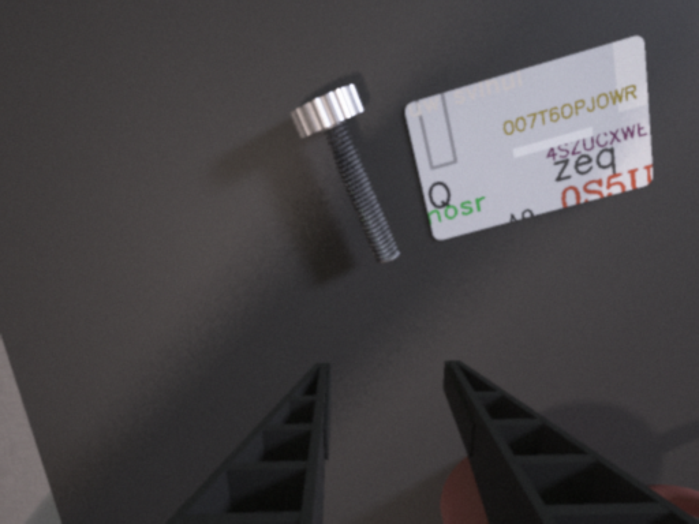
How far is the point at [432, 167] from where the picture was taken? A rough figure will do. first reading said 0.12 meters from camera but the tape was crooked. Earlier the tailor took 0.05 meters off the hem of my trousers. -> about 0.17 meters
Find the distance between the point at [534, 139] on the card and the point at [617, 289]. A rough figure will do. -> about 0.07 meters
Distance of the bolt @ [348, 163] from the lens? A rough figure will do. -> about 0.15 meters
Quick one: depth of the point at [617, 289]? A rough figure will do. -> about 0.18 meters
